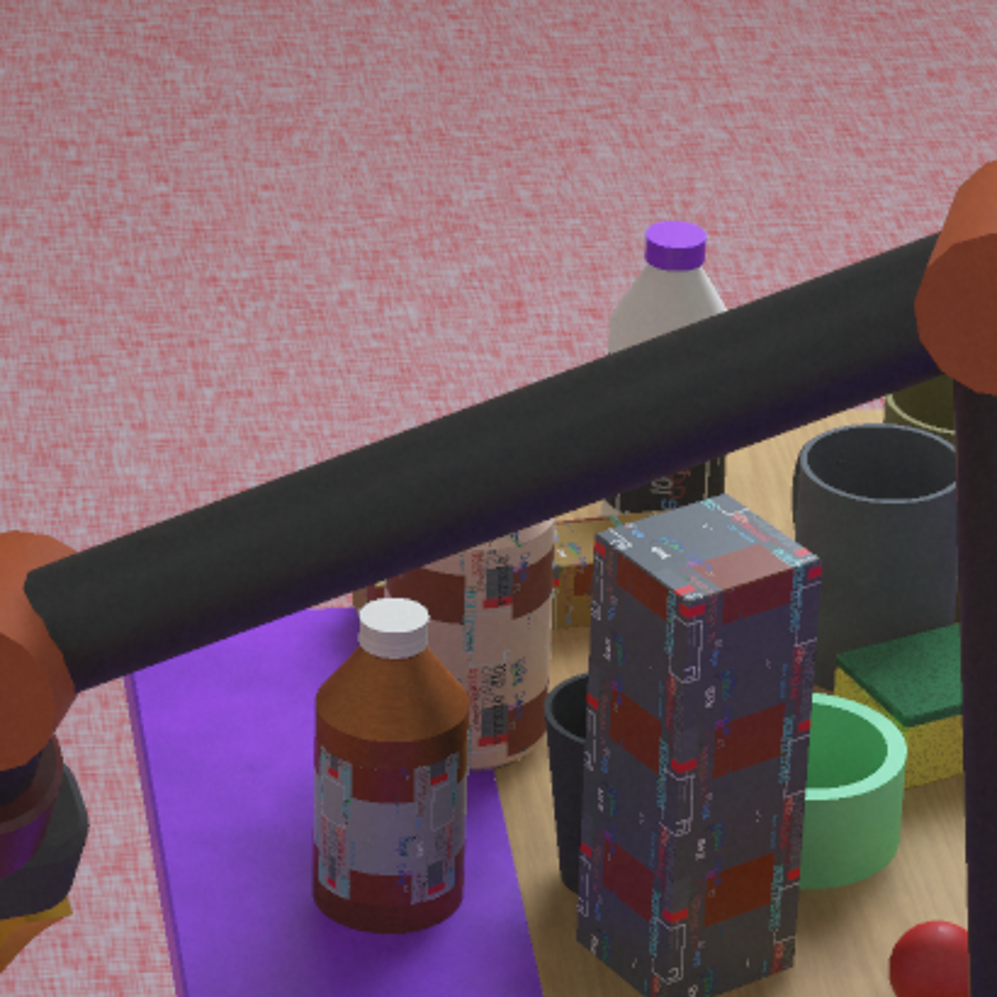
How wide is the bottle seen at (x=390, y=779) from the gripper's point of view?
0.07 m
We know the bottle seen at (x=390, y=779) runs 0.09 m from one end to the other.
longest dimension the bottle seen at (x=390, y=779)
0.09 m
